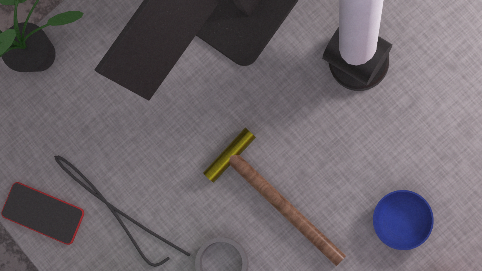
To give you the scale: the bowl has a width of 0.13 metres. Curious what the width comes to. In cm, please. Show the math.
Actual size ~ 13.0 cm (as stated)
Answer: 13.0 cm
